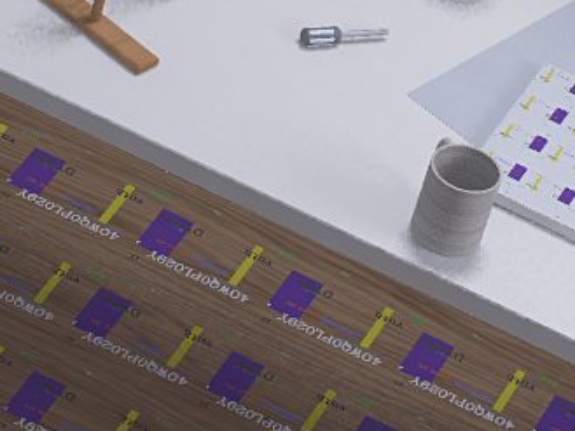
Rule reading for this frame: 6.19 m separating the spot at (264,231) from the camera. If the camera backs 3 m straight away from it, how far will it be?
9.19 m
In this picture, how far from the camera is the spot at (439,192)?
Approx. 4.86 m
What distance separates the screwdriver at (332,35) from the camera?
Approx. 5.14 m
